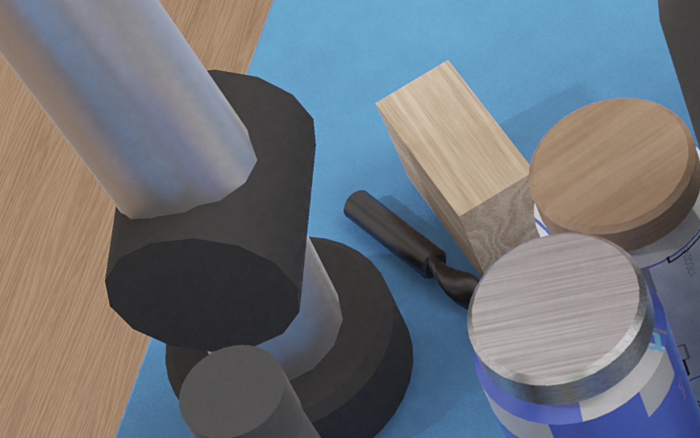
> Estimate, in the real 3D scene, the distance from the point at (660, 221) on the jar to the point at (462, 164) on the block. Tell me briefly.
Around 13.7 cm, point to point.
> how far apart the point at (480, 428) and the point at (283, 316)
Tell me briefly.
It comes to 10.1 cm.
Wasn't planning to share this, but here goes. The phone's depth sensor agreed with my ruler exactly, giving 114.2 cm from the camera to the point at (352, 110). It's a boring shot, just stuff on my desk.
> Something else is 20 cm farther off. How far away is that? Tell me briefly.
Going by the figure you gave, it's 134.2 cm.
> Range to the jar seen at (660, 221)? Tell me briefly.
93.1 cm from the camera.
